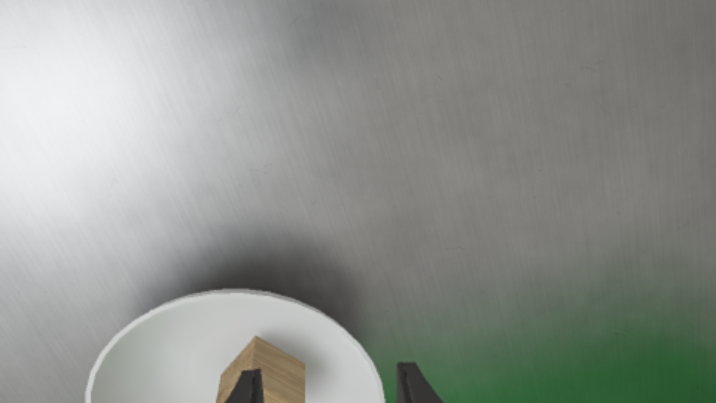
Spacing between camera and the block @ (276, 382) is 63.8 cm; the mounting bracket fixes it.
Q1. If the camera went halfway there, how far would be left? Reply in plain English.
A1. That comes to 31.9 cm.

